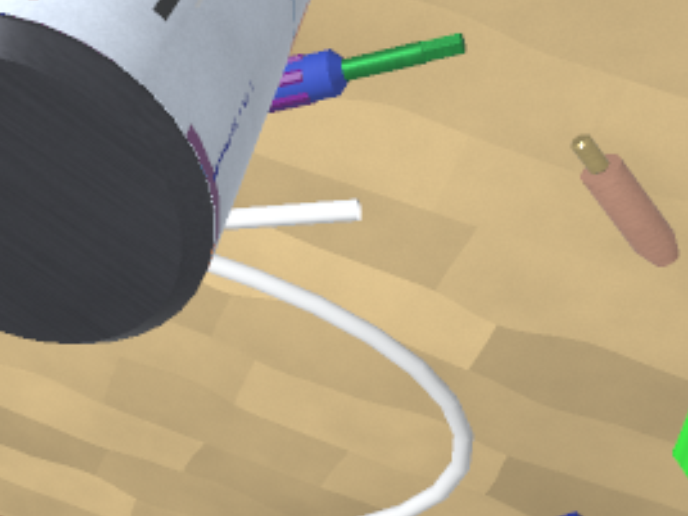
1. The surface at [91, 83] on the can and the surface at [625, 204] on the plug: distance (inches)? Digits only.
6.8
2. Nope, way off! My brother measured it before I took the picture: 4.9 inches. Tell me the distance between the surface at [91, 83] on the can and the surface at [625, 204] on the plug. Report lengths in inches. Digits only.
4.9
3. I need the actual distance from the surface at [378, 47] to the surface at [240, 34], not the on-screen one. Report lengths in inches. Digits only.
2.7
